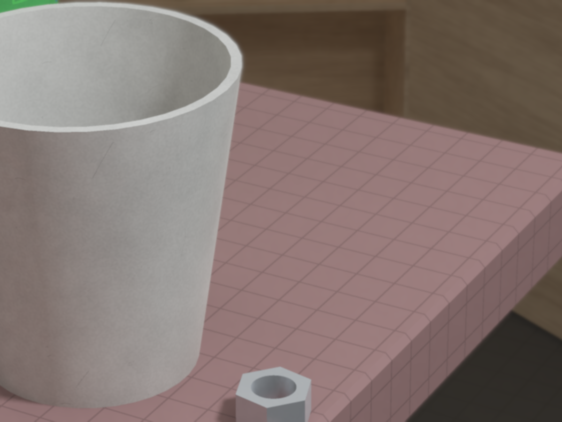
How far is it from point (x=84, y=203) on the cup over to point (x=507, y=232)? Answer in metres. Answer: 0.183 m.
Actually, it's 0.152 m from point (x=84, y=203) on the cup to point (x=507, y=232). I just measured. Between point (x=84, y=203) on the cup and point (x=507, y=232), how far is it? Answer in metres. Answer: 0.152 m.
